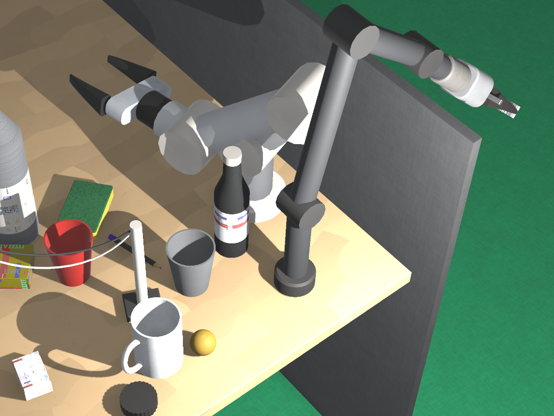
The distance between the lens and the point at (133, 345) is 5.4 feet.
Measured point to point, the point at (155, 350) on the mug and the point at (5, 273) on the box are 1.1 feet apart.
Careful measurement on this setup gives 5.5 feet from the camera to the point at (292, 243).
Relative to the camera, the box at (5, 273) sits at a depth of 5.7 feet.
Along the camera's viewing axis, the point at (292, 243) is 5.5 feet out.
